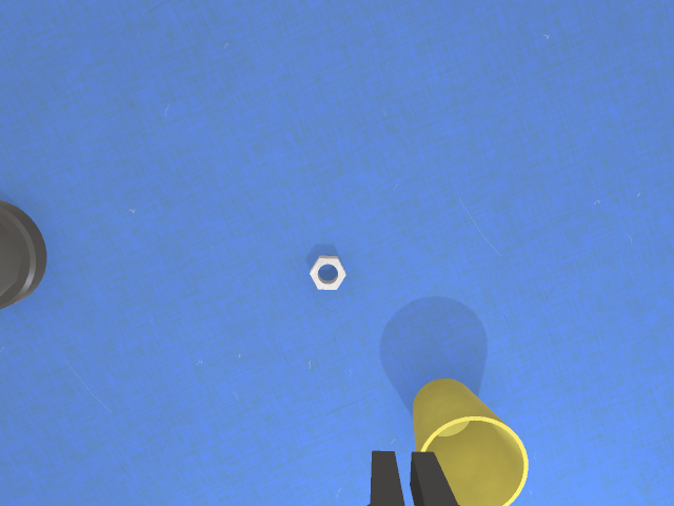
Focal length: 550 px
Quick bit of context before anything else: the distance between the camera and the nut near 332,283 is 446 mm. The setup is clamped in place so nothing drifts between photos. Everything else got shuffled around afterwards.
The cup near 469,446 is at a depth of 456 mm.
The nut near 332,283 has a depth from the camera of 446 mm.
